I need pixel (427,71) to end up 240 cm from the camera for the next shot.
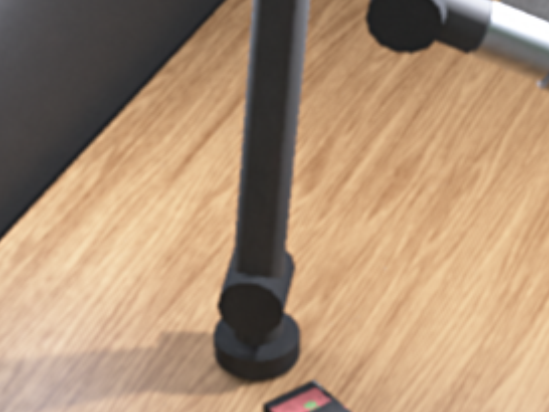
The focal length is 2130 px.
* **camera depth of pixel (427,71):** 276 cm.
